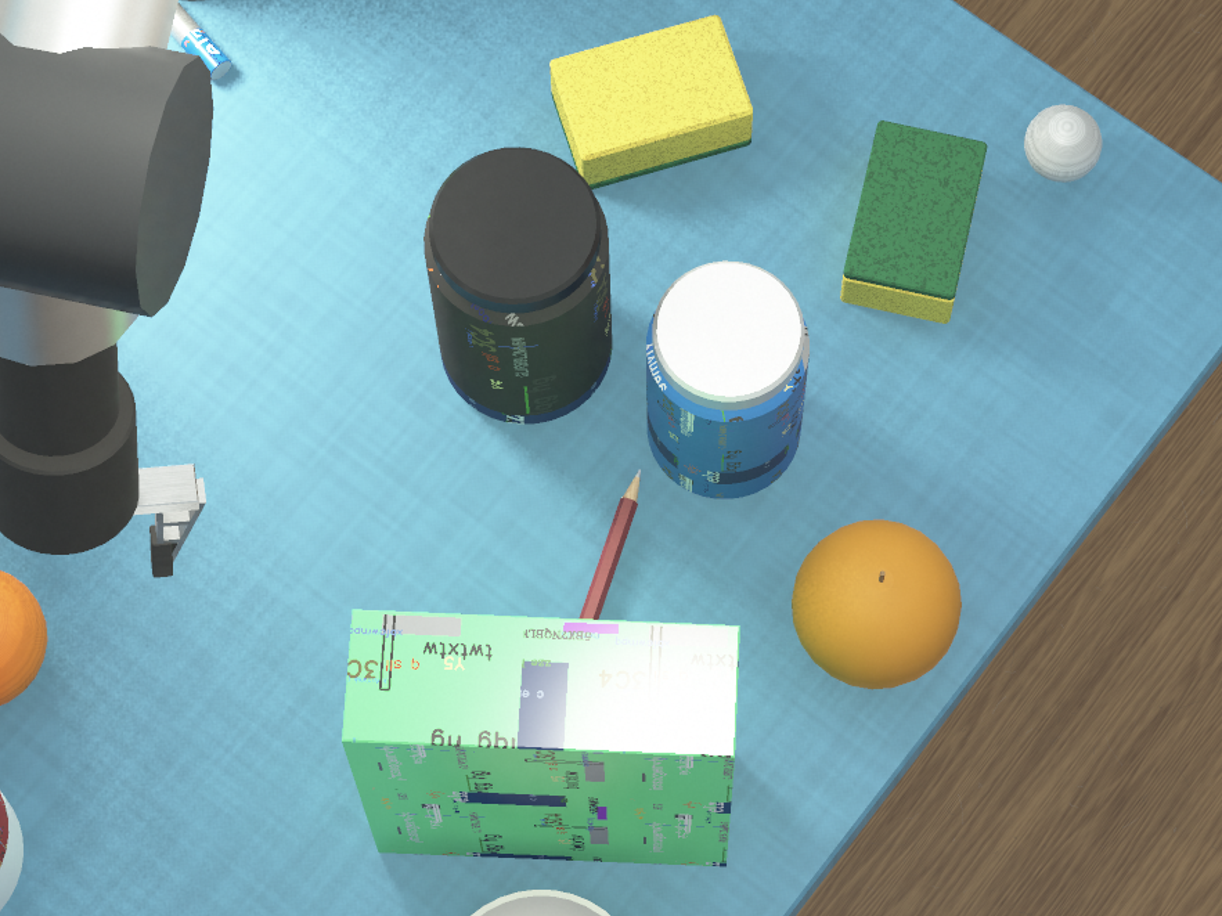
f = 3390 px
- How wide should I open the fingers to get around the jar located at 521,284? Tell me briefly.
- Somewhere near 8 cm.
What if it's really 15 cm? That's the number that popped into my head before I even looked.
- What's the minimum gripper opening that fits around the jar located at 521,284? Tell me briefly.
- 8 cm, roughly.
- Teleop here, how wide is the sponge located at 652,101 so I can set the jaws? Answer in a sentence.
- My estimate is 9 cm.
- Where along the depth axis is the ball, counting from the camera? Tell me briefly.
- Somewhere near 172 cm.
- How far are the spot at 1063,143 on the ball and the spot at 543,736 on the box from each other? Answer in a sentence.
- It's about 47 cm.
